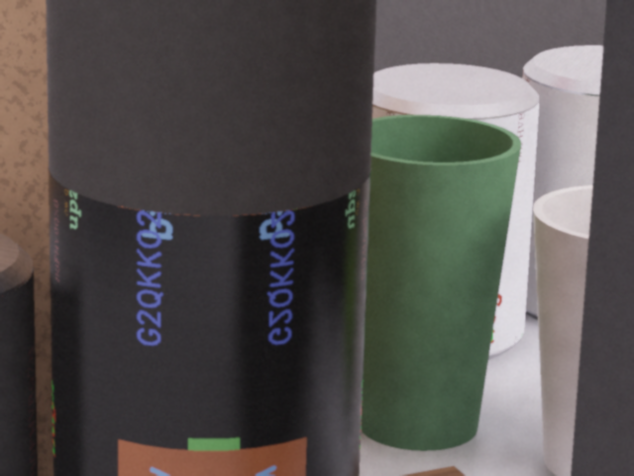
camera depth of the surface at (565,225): 735 mm
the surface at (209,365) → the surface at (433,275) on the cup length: 206 mm
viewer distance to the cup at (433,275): 718 mm
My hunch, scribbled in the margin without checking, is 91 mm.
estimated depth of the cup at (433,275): 718 mm
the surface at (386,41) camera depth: 4018 mm
